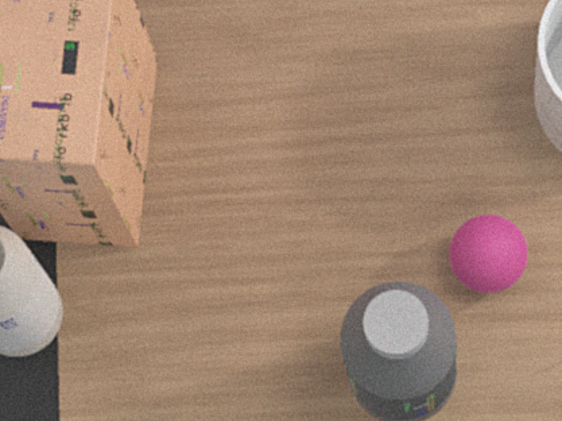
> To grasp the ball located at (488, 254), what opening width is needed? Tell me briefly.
Just about 0.04 metres.
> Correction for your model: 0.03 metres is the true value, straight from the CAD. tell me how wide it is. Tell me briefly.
0.03 metres wide.
